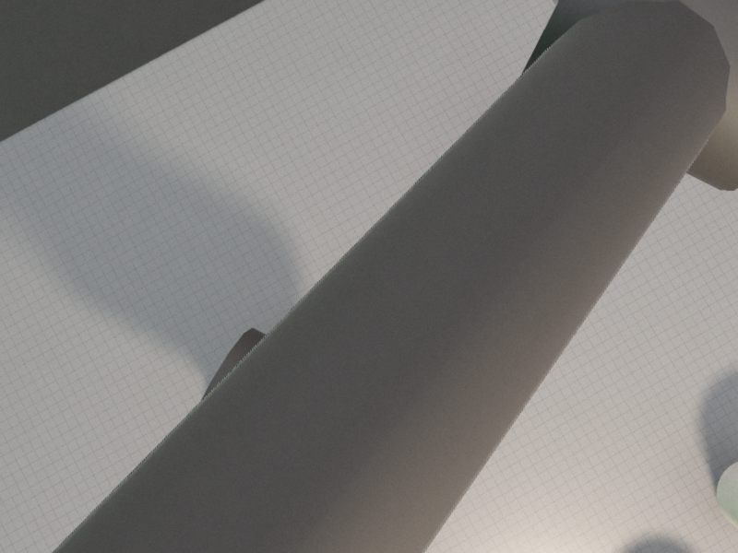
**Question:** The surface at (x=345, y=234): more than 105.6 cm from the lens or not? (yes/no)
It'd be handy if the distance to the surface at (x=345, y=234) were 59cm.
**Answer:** no

